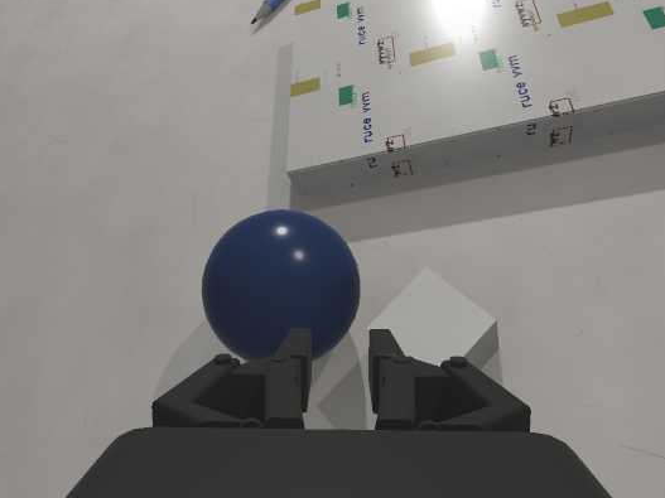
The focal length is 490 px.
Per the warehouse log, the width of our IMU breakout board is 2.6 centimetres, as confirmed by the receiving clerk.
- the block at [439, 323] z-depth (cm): 18
